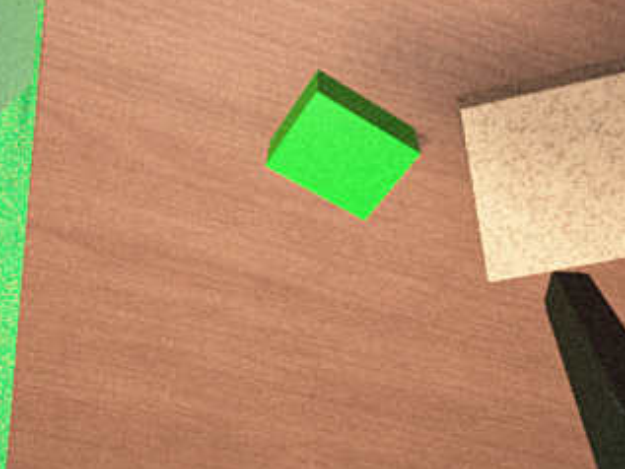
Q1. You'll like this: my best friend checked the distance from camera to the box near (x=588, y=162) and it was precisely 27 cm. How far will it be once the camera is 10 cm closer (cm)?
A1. It works out to 17 cm.

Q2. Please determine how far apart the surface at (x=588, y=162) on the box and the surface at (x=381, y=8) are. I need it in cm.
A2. It comes to 10.9 cm.

